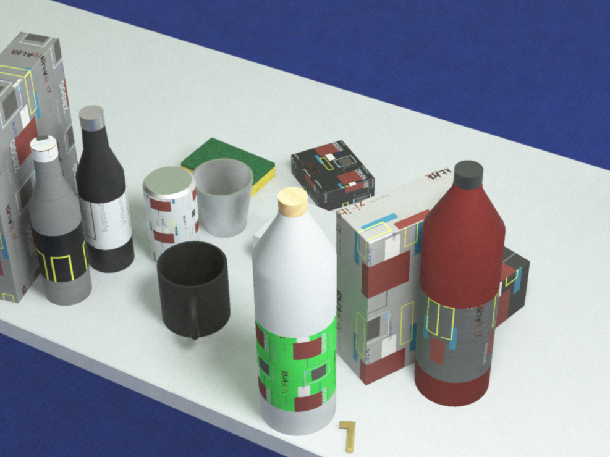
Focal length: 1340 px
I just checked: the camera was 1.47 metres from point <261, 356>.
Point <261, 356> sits 1.47 metres from the camera.
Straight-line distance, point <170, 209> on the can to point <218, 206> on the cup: 0.09 metres.
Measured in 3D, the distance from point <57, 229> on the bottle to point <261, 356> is 0.32 metres.
